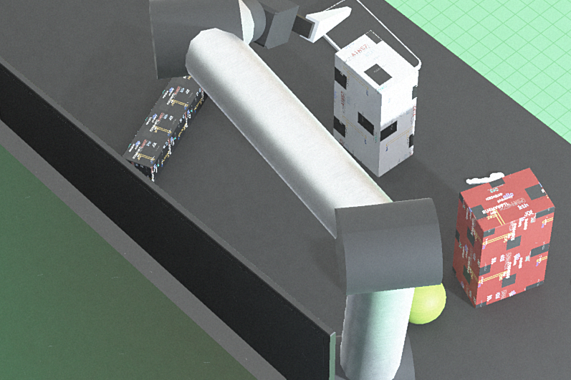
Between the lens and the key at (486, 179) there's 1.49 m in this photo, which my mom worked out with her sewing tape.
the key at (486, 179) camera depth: 1.49 m
